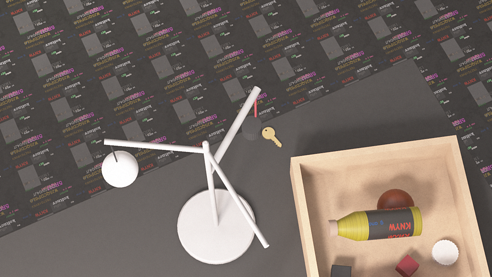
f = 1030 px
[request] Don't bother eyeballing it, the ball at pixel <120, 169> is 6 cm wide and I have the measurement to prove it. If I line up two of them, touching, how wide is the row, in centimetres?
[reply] 12 cm.
